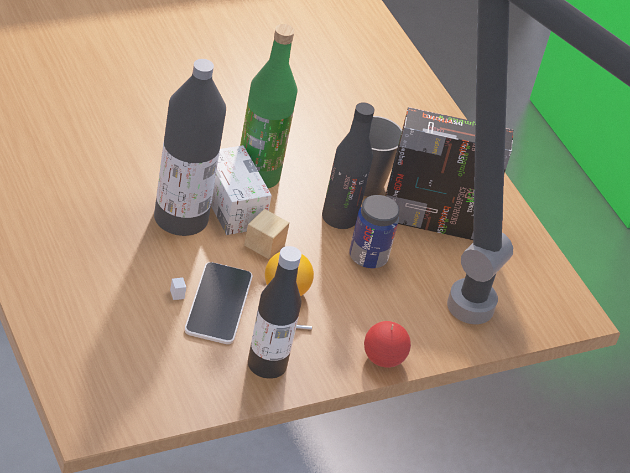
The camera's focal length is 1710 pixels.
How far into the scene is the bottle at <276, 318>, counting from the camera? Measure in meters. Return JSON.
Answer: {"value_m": 2.45}
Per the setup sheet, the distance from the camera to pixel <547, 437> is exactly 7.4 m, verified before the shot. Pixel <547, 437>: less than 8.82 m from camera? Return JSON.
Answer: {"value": true}
